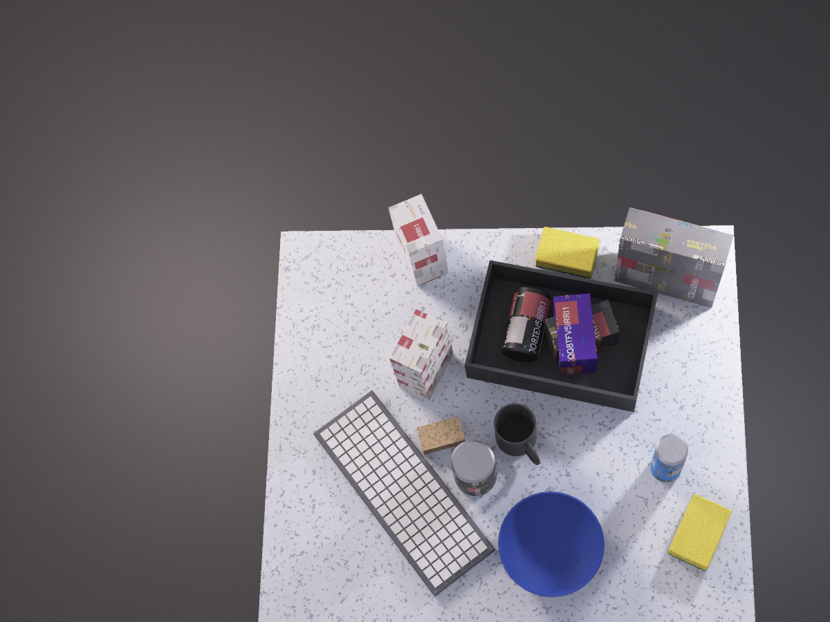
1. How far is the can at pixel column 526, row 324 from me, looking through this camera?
roughly 249cm
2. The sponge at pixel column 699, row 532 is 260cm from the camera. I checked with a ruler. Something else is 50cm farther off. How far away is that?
310cm
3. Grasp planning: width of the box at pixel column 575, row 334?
roughly 7cm
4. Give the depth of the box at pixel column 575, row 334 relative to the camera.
roughly 268cm
